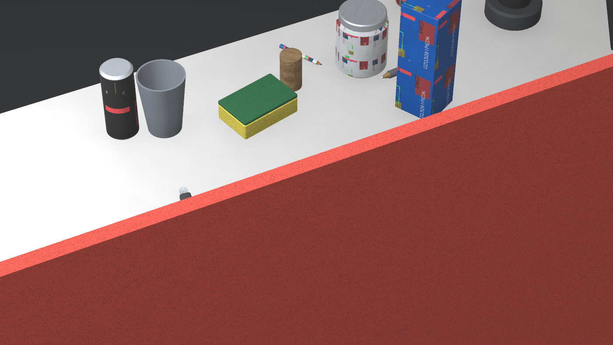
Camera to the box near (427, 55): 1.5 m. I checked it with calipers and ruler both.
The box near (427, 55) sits 1.5 m from the camera.
